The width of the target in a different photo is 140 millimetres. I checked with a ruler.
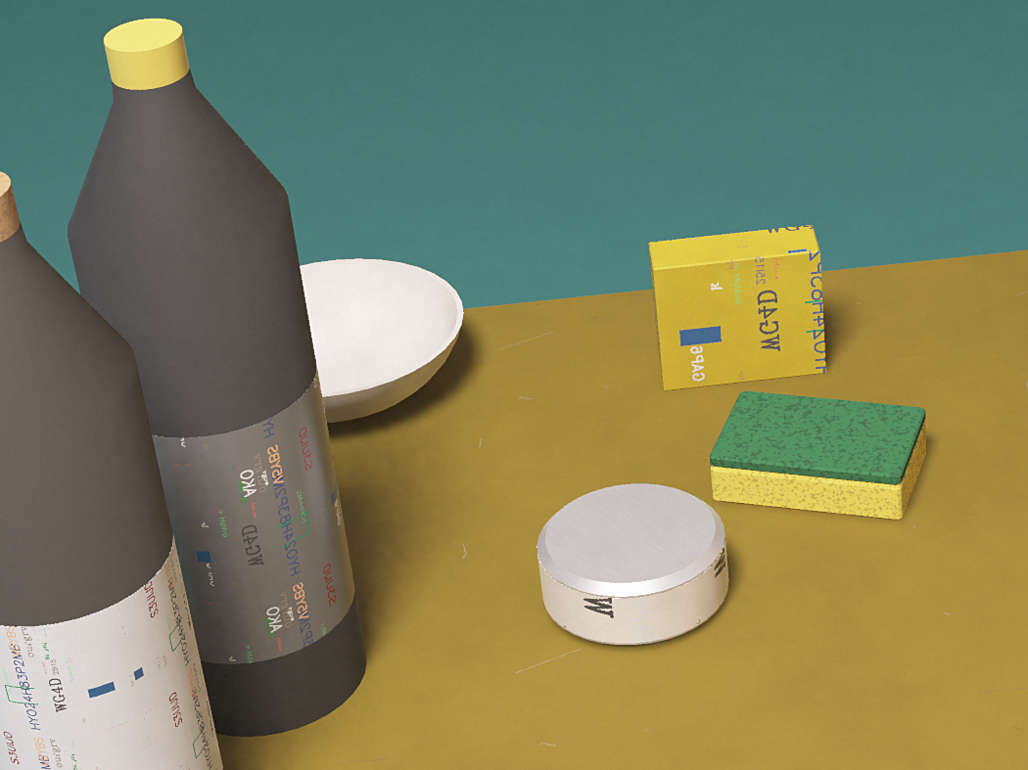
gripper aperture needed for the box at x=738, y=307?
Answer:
84 millimetres
